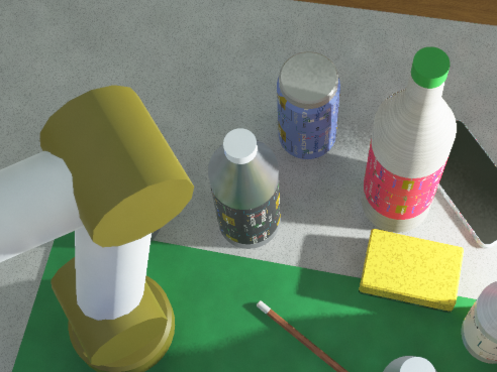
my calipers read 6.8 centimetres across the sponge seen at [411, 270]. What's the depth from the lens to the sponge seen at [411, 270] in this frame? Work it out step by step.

True size = 6.8 cm (given)
Edge pixels: (405, 302), (419, 238)
Size in pixels = √((419 − 405)² + (302 − 238)²) = 66 px
Focal length ≈ 930 px
Depth = focal length × true size / size in pixels = 930 × 6.8 / 66 = 95.8 cm
